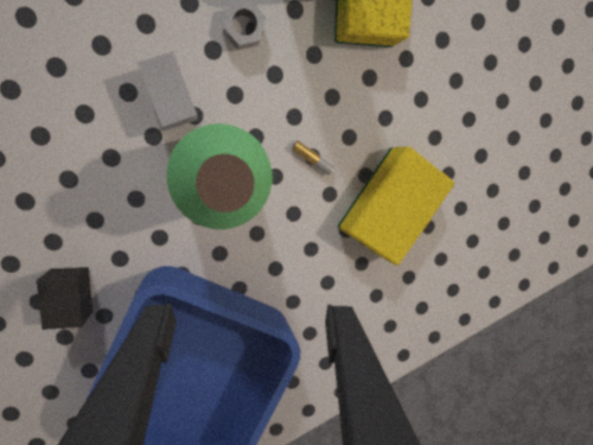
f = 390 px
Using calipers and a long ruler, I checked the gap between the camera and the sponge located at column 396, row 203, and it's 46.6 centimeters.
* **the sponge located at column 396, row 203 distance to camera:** 46.6 centimeters.
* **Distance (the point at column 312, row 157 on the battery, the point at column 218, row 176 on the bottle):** 23 centimeters.
